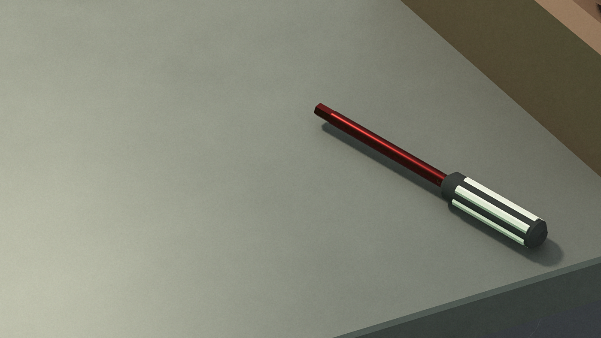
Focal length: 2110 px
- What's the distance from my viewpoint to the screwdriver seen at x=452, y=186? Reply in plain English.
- Approximately 98.4 centimeters.
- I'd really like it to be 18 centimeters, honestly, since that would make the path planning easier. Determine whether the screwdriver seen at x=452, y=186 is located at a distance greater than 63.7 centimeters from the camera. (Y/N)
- Y.
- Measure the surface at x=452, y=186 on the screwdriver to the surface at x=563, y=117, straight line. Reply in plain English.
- Approximately 6.7 centimeters.
